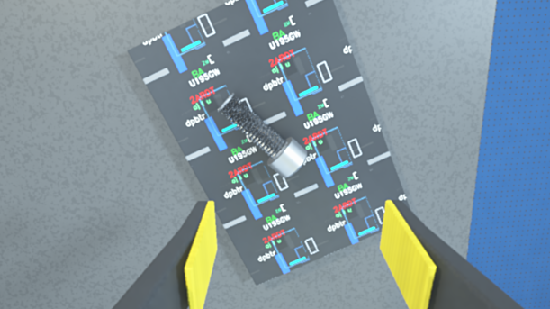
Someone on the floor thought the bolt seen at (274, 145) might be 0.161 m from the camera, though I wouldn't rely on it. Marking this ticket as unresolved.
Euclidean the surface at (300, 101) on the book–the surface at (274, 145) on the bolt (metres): 0.038
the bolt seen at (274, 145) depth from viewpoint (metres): 0.225
